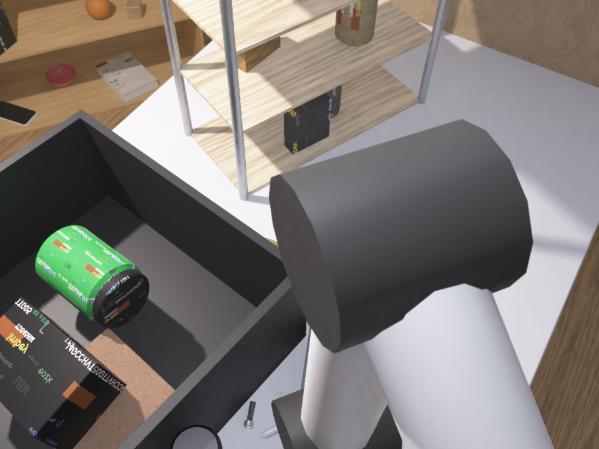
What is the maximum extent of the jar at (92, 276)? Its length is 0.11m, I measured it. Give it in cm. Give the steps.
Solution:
Real size ≈ 11.0 cm (your figure)
So the length is 11.0 cm.
